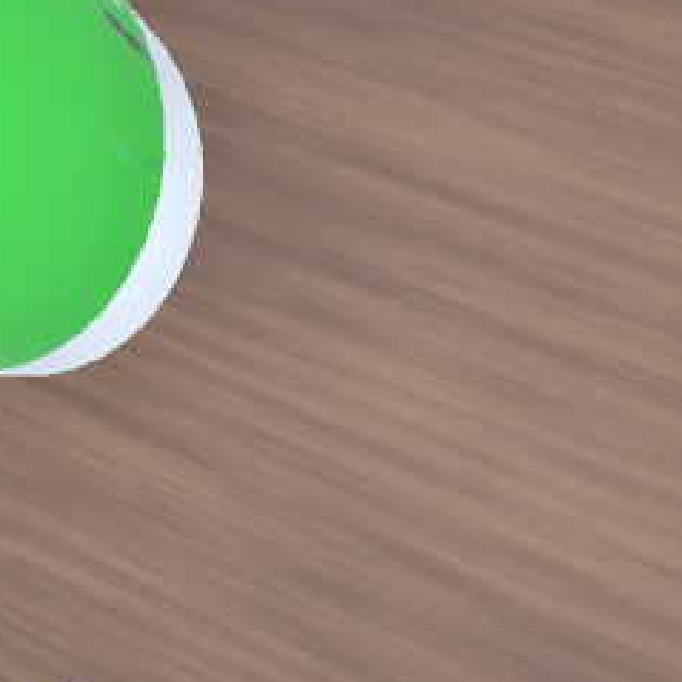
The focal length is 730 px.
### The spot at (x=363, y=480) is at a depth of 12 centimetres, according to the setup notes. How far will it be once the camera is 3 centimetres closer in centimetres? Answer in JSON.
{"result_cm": 9}

